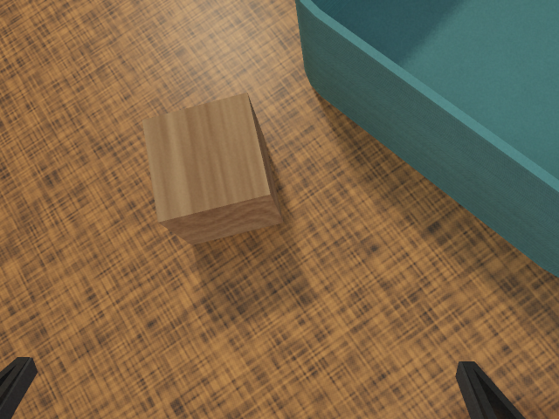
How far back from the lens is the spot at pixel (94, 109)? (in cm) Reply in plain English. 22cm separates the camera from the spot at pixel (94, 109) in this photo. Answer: Along the camera's viewing axis, the spot at pixel (94, 109) is 22cm out.
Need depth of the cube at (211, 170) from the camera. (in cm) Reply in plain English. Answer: Along the camera's viewing axis, the cube at (211, 170) is 16.4cm out.
